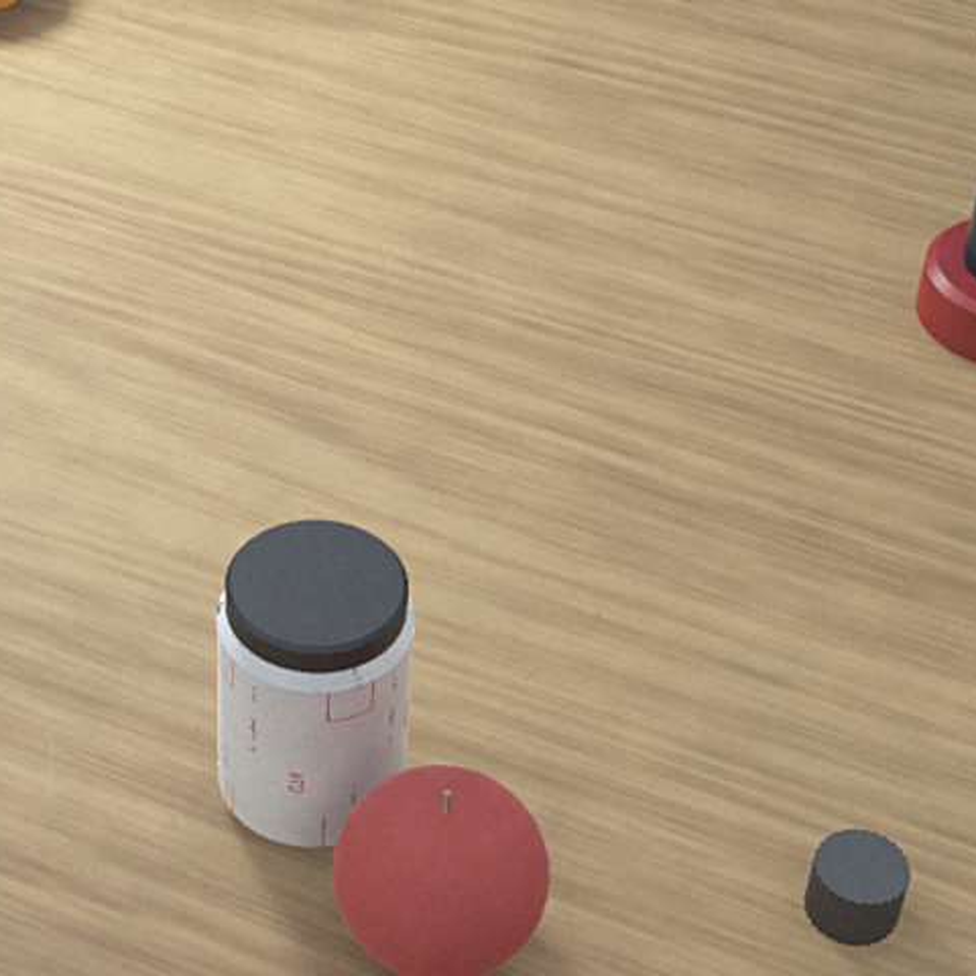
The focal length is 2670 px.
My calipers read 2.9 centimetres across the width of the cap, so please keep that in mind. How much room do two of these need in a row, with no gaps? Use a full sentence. It works out to 5.8 centimetres.
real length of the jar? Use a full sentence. The longest visible dimension of the jar is 10.7 centimetres.
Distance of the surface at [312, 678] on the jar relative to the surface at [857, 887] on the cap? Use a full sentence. A straight line from the surface at [857, 887] on the cap to the surface at [312, 678] on the jar would be 18.2 centimetres long.
